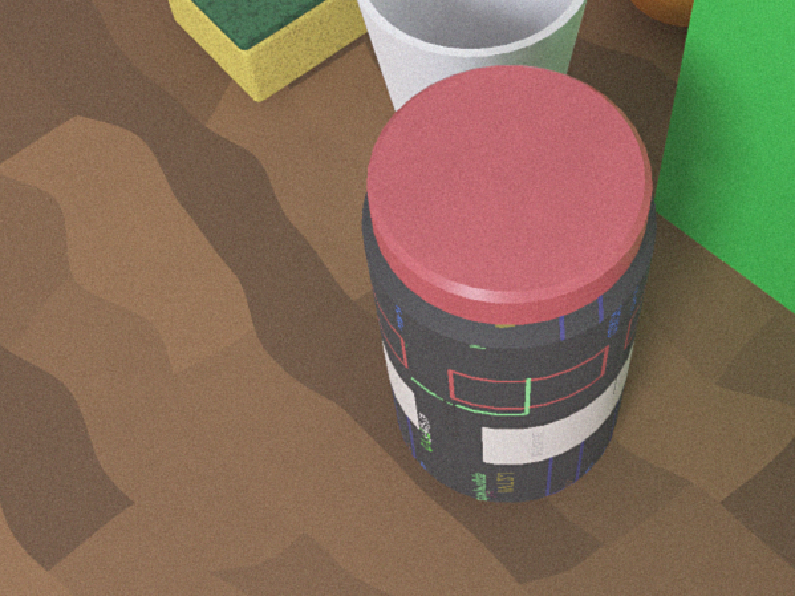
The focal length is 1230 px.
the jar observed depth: 28.8 cm
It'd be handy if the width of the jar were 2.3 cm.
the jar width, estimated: 7.1 cm
